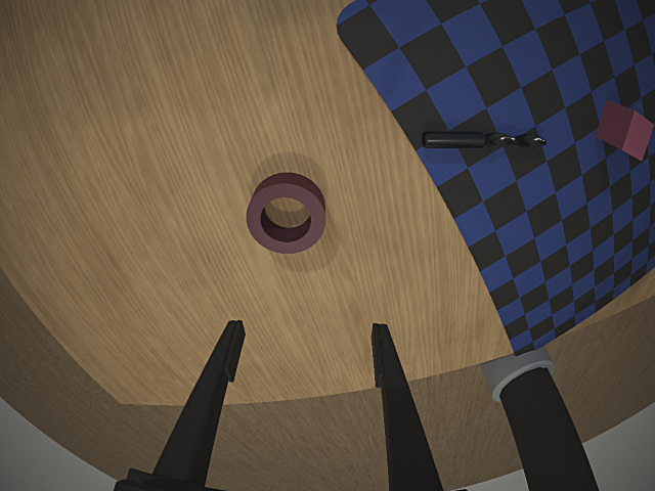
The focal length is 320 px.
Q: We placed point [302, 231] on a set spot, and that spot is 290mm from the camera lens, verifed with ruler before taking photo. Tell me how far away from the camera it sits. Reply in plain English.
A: Point [302, 231] has a depth from the camera of 290mm.
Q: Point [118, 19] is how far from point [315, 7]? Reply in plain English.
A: The straight-line distance between point [315, 7] and point [118, 19] is 169mm.
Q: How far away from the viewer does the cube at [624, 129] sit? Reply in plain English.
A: The camera is separated from the cube at [624, 129] by 202mm.
